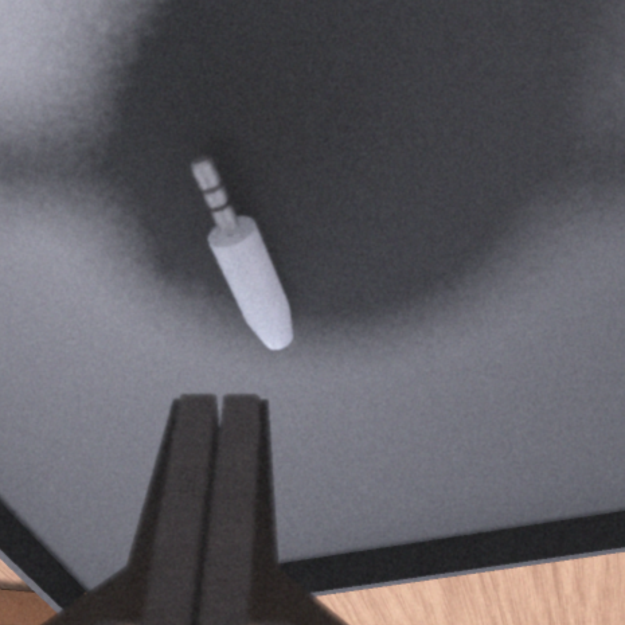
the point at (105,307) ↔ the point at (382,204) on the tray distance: 5.5 centimeters
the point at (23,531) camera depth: 18.1 centimeters
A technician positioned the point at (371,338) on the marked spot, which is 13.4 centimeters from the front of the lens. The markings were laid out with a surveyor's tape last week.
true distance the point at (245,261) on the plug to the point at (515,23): 5.2 centimeters
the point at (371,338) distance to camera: 13.4 centimeters
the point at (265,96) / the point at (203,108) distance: 0.9 centimeters
